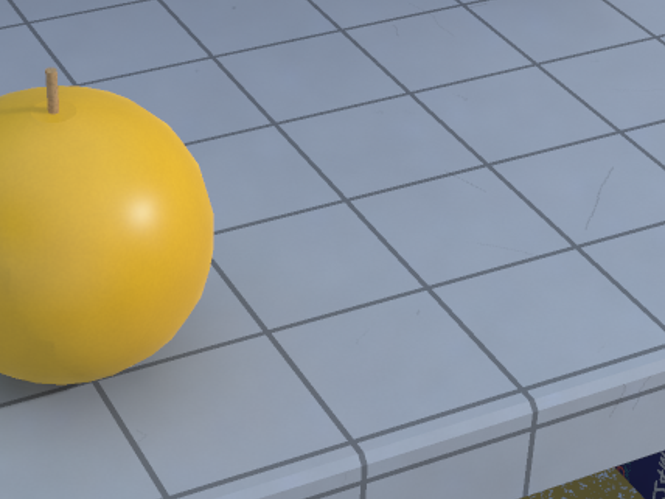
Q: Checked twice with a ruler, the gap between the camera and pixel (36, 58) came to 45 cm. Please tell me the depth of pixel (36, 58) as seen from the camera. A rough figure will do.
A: 45 cm
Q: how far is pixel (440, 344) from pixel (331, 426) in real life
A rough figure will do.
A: 3 cm
